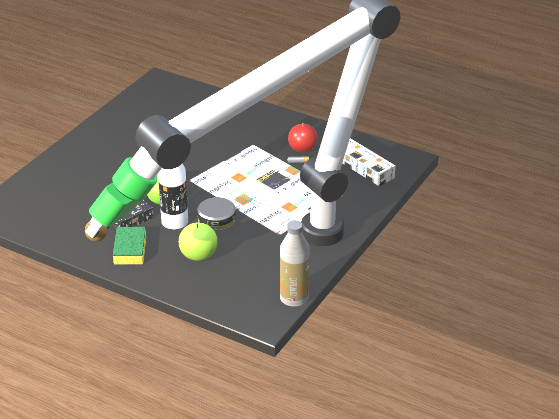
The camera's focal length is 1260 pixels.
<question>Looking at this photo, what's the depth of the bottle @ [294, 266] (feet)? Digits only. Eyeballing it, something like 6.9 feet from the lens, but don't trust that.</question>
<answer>8.3</answer>
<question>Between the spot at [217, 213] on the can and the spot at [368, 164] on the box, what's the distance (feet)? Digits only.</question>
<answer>1.3</answer>
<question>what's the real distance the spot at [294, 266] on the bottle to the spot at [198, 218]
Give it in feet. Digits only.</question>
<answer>1.2</answer>
